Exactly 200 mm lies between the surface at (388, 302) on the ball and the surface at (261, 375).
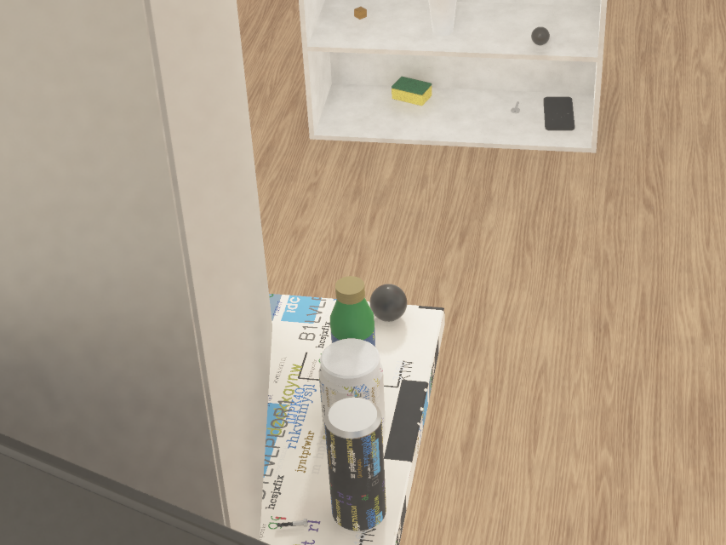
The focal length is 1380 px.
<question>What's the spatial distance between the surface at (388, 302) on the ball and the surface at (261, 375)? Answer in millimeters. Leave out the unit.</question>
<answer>200</answer>
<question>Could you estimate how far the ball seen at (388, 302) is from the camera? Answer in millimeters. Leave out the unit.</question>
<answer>1571</answer>
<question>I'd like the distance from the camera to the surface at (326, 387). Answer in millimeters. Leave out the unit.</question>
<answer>1408</answer>
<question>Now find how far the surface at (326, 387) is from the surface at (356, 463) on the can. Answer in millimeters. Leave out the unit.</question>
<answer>138</answer>
